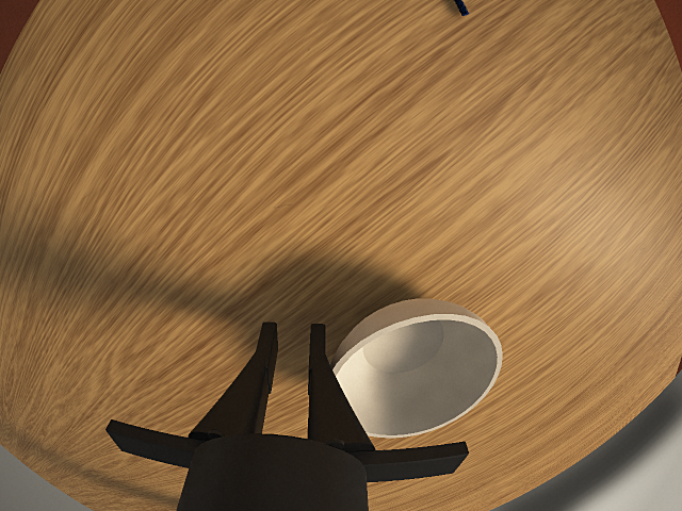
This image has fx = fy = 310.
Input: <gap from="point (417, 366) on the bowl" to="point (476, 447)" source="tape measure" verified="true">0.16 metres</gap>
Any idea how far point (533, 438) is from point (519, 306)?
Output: 0.209 metres
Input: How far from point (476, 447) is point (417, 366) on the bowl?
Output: 0.16 metres
